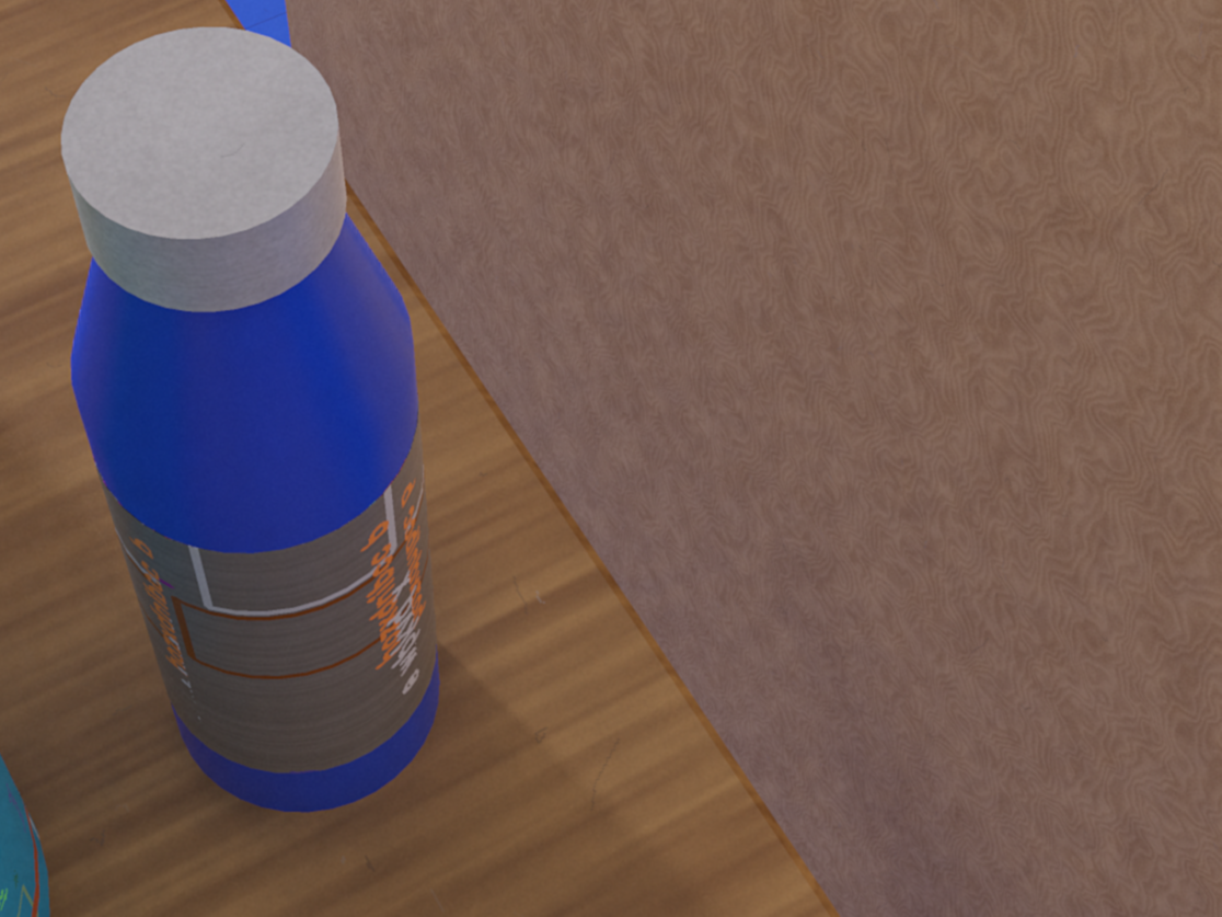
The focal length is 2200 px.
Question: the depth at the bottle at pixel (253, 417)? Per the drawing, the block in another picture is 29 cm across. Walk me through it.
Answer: True span ≈ 4.1 cm
Opposite edges: (97, 466), (415, 370)
Apparent span = sqrt((415 - 97)^2 + (466 - 370)^2) = 332 px
Distance from the camera = focal length * true span / apparent span = 2200 * 4.1 / 332 = 27.2 cm
